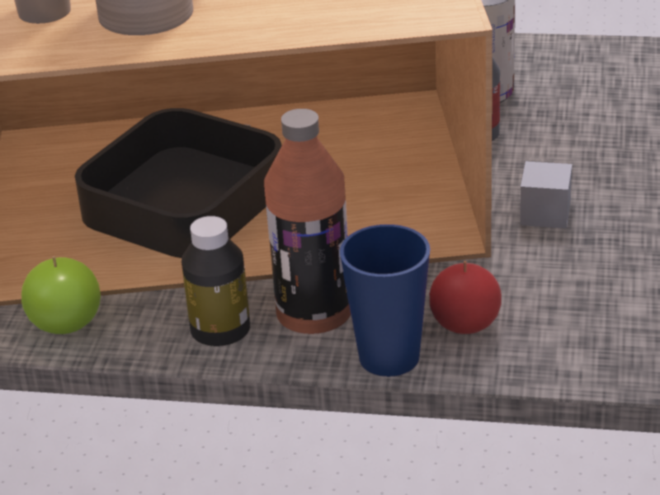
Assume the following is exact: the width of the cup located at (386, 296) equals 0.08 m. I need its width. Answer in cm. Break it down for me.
Actual span ≈ 8.0 cm, as given
So the width is 8.0 cm.
